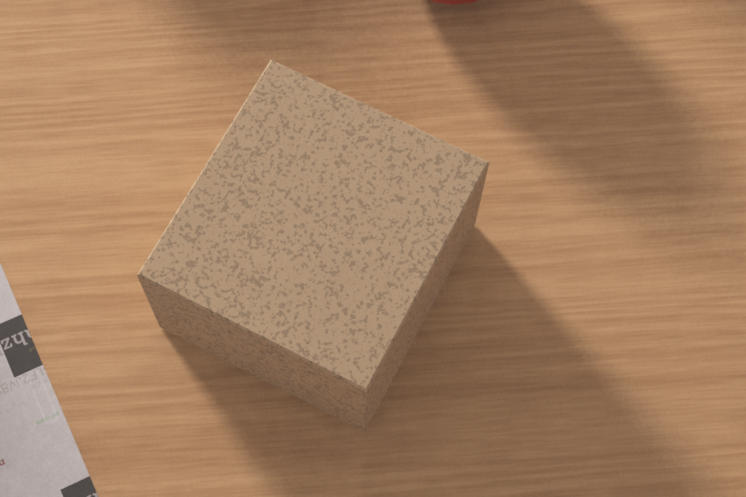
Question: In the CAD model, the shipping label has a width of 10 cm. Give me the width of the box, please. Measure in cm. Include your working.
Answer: Distance from the camera ≈ 54.2 cm
Opposite edges: (196, 179), (434, 300)
Apparent size = √((434 − 196)² + (300 − 179)²) = 267 px
Focal length ≈ 1320 px
Real size = distance from the camera × apparent size ÷ focal length = 54.2 × 267 ÷ 1320 = 11.0 cm
